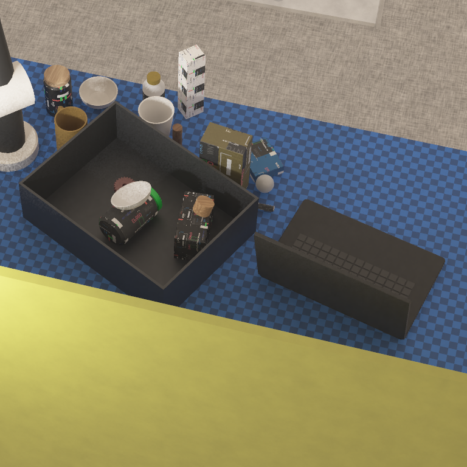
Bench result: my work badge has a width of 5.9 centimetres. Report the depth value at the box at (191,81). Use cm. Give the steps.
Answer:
Actual size ≈ 5.8 cm
Endpoints: (178, 81), (204, 82)
Size in the image = √((204 − 178)² + (82 − 81)²) = 26 px
Focal length ≈ 1410 px
Depth = focal length × actual size ÷ size in the image = 1410 × 5.8 ÷ 26 = 314.5 cm
